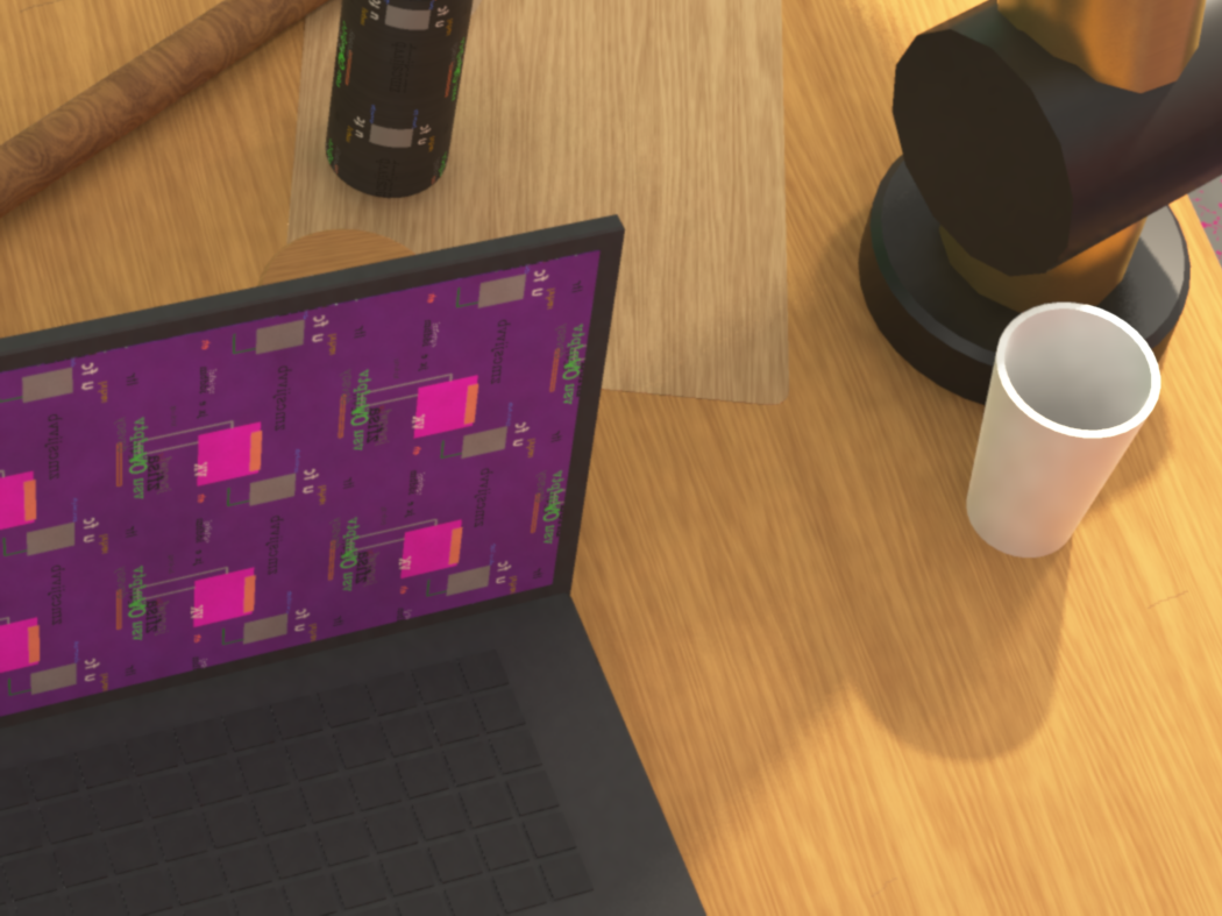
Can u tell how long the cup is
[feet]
0.4 ft.
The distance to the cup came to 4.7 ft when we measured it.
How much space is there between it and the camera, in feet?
4.7 ft.
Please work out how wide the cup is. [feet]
0.2 ft.
